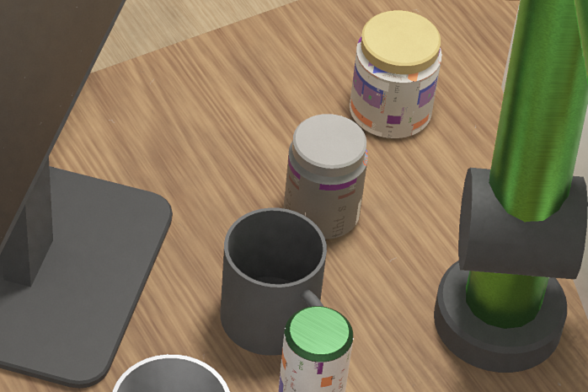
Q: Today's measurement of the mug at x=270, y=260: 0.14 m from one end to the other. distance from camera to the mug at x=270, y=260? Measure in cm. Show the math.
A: Real size = 14.0 cm (given)
Edges: (269, 355), (277, 208)
Size in the image = √((277 − 269)² + (355 − 208)²) = 147 px
Focal length ≈ 1850 px
Depth = focal length × real size ÷ size in the image = 1850 × 14.0 ÷ 147 = 176.2 cm
